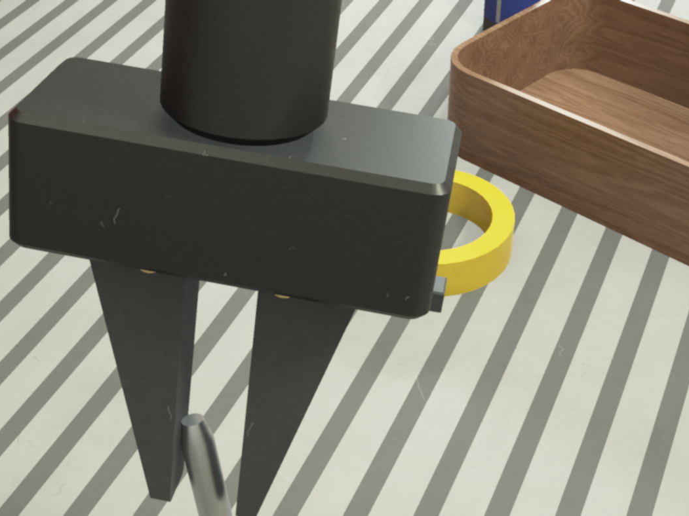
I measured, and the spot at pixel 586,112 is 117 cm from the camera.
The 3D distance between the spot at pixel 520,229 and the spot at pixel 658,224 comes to 11 cm.
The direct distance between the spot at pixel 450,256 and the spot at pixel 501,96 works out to 17 cm.
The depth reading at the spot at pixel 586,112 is 117 cm.
